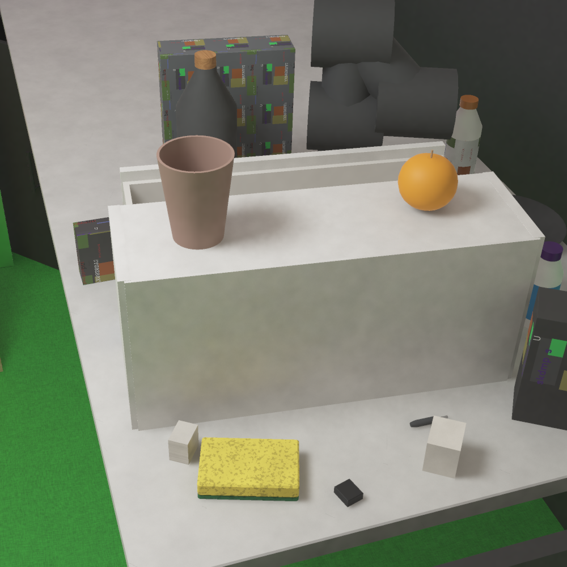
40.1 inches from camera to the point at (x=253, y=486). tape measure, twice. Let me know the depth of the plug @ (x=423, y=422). 44.4 inches.
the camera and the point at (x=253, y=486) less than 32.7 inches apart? Nope.
